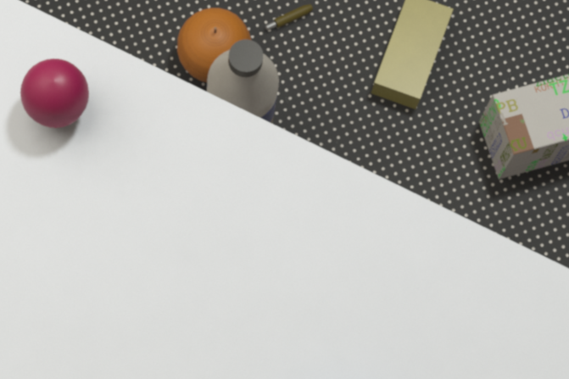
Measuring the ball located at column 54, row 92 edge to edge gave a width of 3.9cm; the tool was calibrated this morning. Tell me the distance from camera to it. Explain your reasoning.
True size = 3.9 cm, as given
Opposite edges: (20, 93), (88, 93)
Size in pixels = 88 − 20 = 68 px
Focal length ≈ 1720 px
Depth = focal length × true size / size in pixels = 1720 × 3.9 / 68 = 98.6 cm
